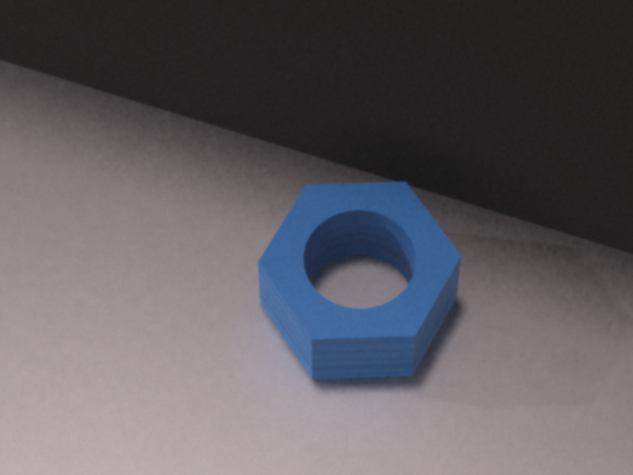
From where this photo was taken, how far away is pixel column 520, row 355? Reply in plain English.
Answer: 31.9 cm, roughly.
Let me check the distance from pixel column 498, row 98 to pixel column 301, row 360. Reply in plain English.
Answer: Approximately 4.9 cm.
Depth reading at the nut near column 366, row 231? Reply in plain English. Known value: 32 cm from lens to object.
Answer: The depth is 32 cm.
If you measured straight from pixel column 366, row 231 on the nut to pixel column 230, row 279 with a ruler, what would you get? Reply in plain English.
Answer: It comes to 2.2 cm.
